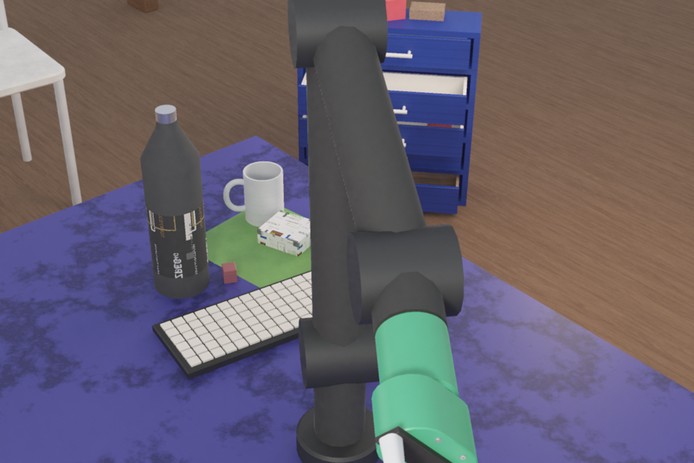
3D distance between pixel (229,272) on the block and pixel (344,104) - 705 mm.
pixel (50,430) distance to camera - 1389 mm.
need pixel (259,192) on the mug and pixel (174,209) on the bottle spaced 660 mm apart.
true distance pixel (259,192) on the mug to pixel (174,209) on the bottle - 254 mm.
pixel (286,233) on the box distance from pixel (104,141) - 1962 mm.
